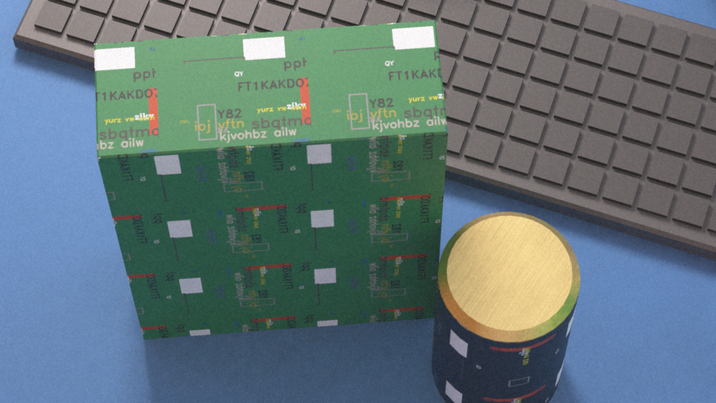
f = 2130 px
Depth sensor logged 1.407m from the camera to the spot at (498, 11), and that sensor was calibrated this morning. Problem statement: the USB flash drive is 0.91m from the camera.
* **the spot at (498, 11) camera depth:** 1.407m
